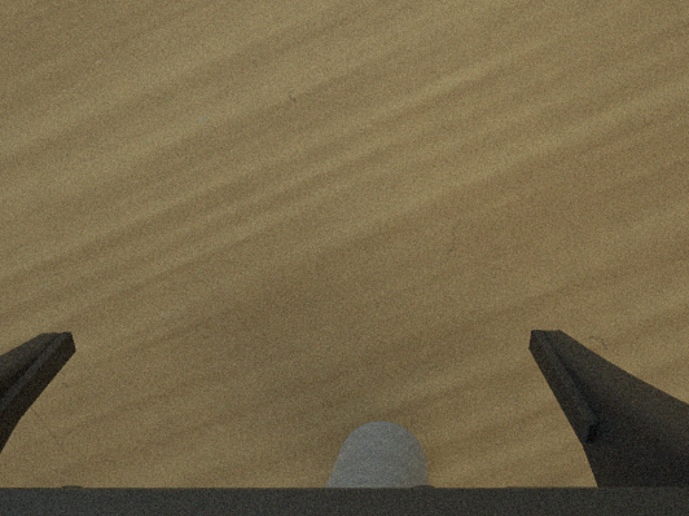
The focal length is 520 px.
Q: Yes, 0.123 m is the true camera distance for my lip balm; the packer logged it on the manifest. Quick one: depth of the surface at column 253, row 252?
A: ~0.138 m.
